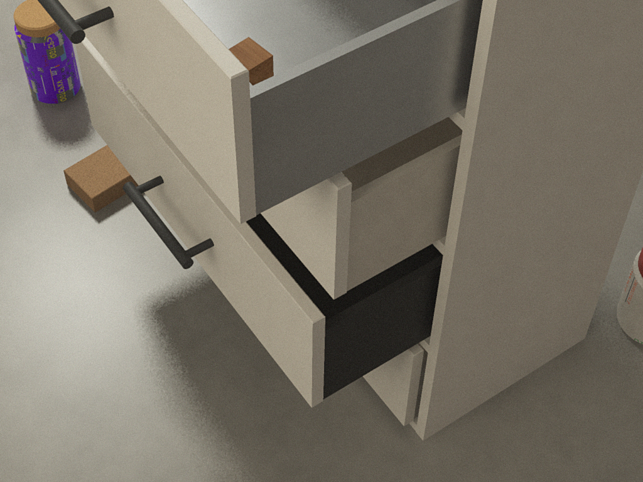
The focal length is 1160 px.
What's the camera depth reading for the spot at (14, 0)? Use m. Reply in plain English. In camera coordinates, the spot at (14, 0) has a depth of 1.568 m.
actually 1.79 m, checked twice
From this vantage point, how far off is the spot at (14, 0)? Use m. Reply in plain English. Along the camera's viewing axis, the spot at (14, 0) is 1.79 m out.
